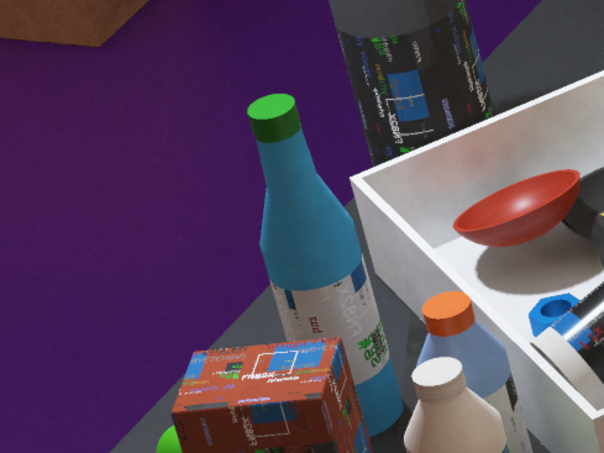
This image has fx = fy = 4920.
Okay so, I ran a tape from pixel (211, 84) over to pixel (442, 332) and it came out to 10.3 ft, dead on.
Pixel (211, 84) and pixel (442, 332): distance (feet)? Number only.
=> 10.3
